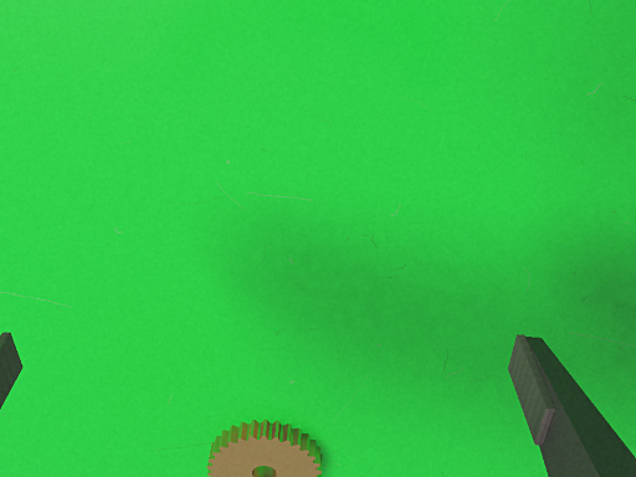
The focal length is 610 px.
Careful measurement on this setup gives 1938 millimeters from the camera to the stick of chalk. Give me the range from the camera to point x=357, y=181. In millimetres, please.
208 millimeters
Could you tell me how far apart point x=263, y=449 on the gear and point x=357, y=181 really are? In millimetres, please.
136 millimeters
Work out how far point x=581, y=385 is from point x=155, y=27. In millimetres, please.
218 millimeters
